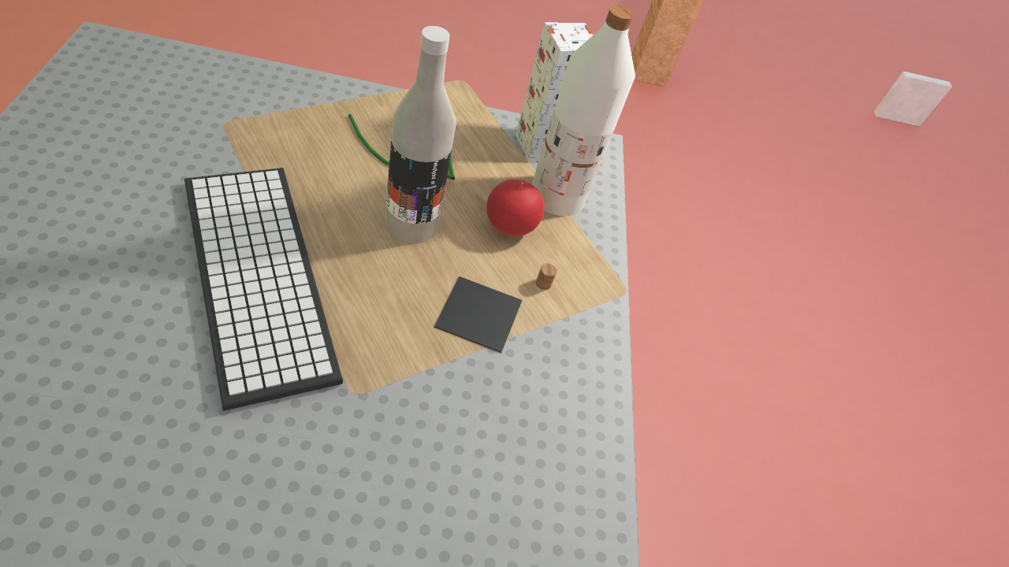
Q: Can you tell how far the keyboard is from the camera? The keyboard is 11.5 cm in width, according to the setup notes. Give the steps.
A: Real span ≈ 11.5 cm (your figure)
Edge pixels: (204, 294), (311, 270)
Apparent span = √((311 - 204)² + (294 - 270)²) = 110 px
Focal length ≈ 690 px
Distance = focal length × real span / apparent span = 690 × 11.5 / 110 = 72.1 cm
